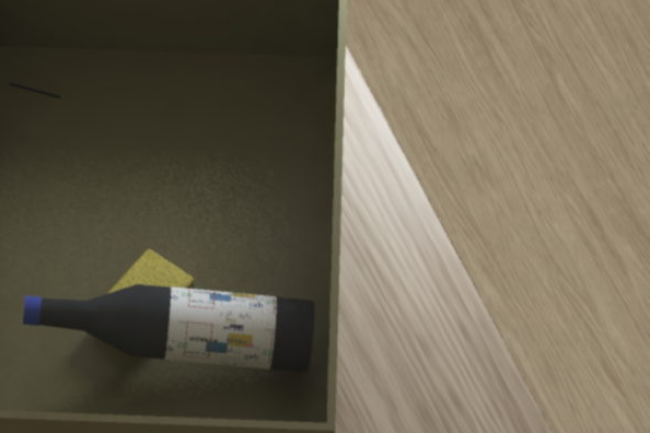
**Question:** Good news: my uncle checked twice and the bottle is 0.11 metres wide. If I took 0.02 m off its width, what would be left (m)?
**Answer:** 0.09 m.

